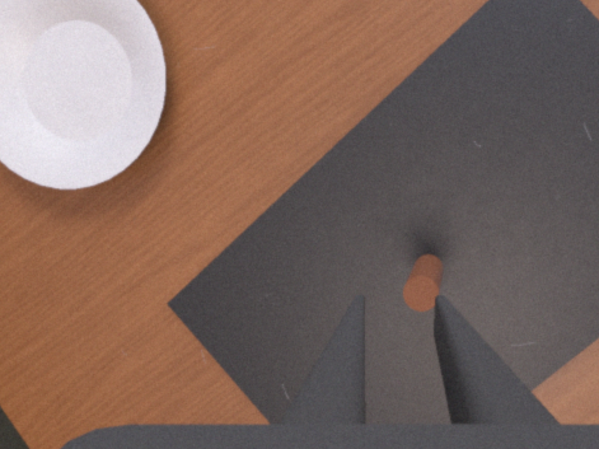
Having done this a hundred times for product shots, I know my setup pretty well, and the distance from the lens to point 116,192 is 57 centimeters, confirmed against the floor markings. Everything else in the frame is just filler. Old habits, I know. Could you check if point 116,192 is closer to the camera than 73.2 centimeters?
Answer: Yes
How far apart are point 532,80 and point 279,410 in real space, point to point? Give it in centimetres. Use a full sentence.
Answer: Point 532,80 and point 279,410 are 36.1 centimeters apart.
